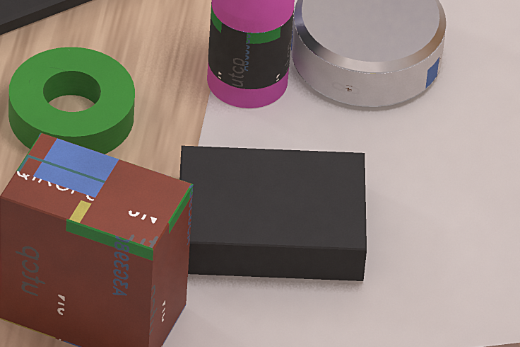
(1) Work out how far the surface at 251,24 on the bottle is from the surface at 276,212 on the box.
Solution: 11 centimetres
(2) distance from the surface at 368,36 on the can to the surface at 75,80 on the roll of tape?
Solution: 16 centimetres
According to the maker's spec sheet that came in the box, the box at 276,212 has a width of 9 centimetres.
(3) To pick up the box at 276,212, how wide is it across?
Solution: 9 centimetres
